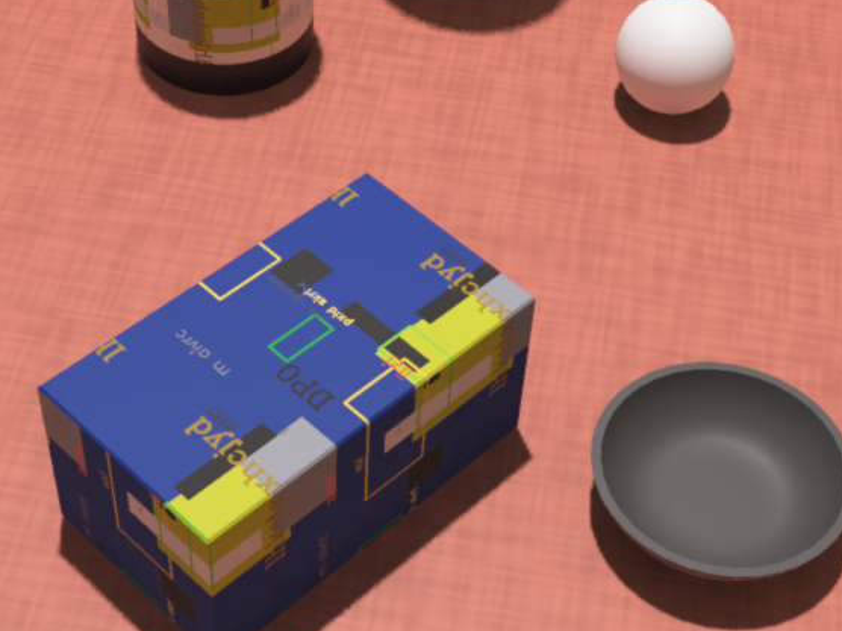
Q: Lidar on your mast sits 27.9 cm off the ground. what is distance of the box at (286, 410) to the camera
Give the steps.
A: Actual size ≈ 13.7 cm
Edge pixels: (99, 548), (472, 251)
Apparent size = √((472 − 99)² + (548 − 251)²) = 477 px
Focal length ≈ 1770 px
Distance = focal length × actual size ÷ apparent size = 1770 × 13.7 ÷ 477 = 50.8 cm
